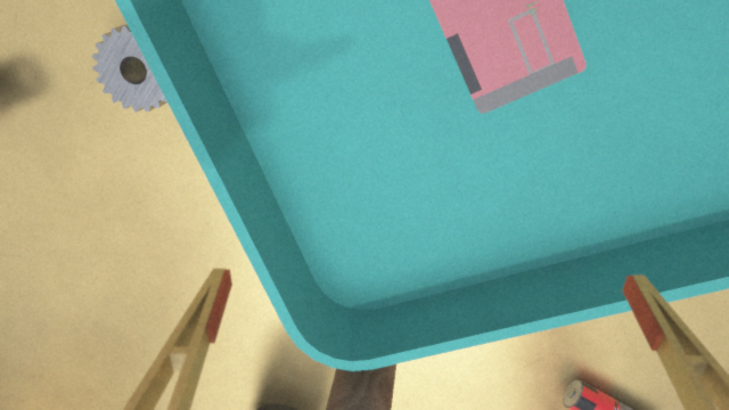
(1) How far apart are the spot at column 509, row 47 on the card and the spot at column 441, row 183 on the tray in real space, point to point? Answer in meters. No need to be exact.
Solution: 0.08 m
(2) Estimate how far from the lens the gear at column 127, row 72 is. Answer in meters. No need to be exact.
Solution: 0.3 m
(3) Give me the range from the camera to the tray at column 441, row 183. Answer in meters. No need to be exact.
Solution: 0.32 m
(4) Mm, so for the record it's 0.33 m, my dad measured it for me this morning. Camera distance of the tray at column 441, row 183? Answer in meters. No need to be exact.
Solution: 0.33 m
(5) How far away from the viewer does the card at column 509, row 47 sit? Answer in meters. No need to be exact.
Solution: 0.29 m
